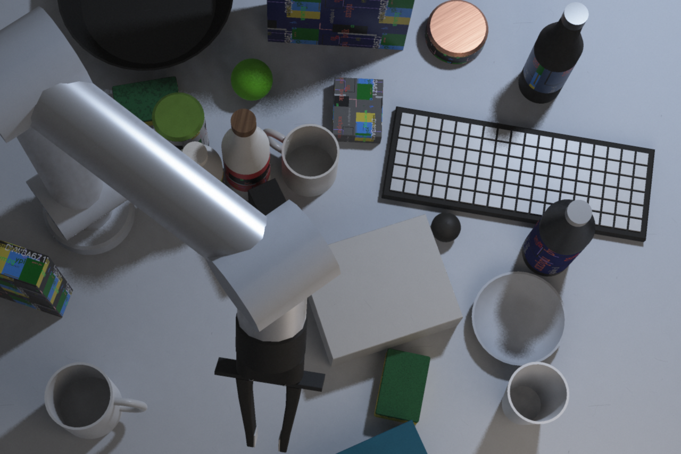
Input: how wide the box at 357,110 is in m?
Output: Maybe 0.07 metres.
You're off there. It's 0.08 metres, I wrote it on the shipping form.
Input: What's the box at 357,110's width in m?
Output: It's 0.08 metres, as stated.
